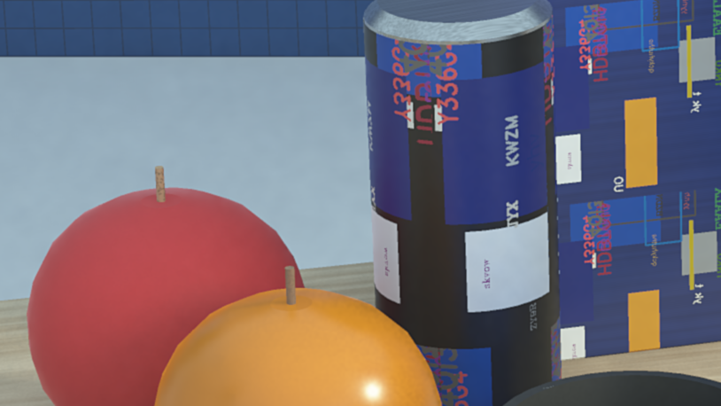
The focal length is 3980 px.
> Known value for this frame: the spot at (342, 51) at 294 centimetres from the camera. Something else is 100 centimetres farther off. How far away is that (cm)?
394 centimetres
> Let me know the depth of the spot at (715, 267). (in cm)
around 103 centimetres
